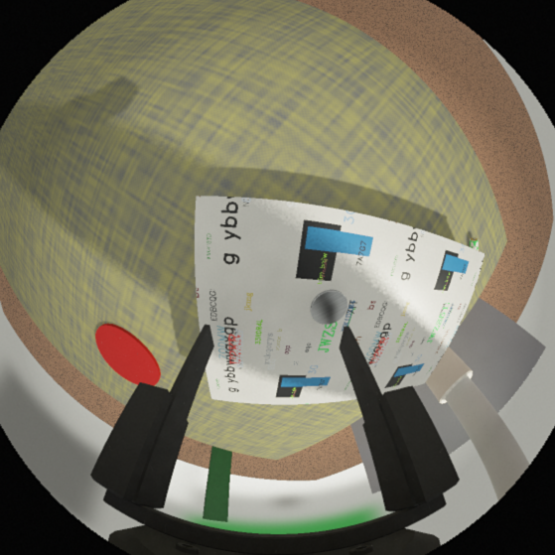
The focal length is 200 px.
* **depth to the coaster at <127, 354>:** 0.16 m
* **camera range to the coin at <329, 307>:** 0.11 m
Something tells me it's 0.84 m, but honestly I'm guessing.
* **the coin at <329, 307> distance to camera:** 0.11 m
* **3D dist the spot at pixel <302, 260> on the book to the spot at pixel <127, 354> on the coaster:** 0.21 m
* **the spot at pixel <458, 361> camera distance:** 0.24 m
